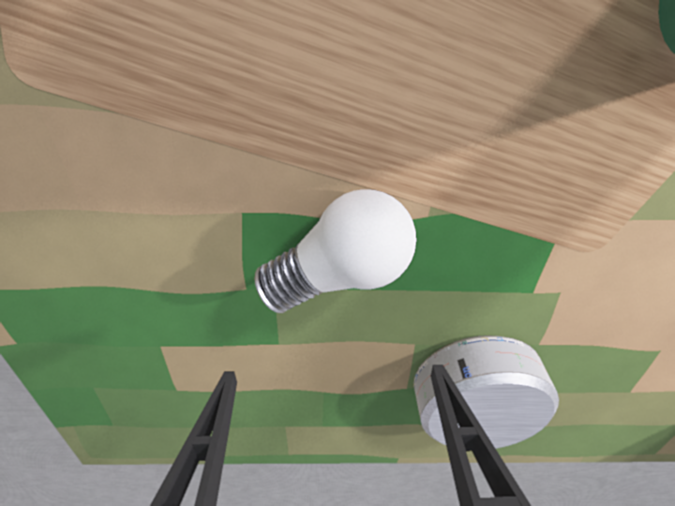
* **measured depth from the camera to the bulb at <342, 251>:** 163 mm
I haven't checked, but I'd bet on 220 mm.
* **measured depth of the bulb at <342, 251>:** 163 mm
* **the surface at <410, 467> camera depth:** 2258 mm
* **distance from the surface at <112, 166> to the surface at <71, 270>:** 74 mm
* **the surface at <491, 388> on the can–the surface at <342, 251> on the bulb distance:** 136 mm
